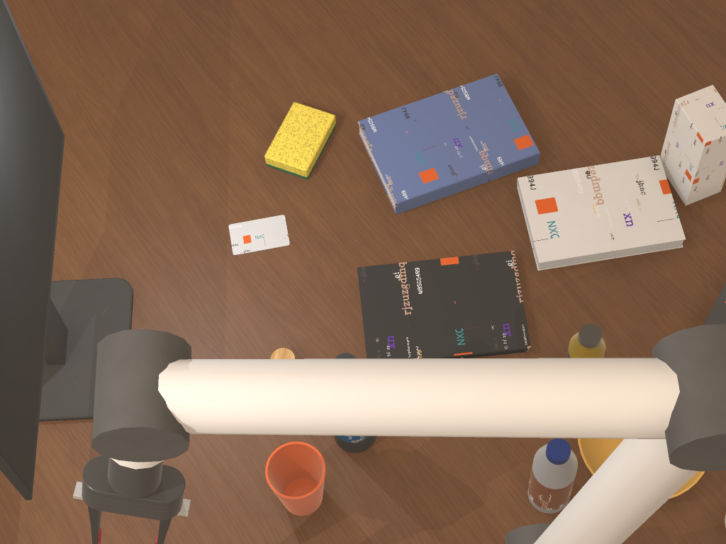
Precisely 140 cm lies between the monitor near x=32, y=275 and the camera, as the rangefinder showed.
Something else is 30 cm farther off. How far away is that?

170 cm.

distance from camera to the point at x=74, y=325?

157 cm.

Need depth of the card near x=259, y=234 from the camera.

163 cm.

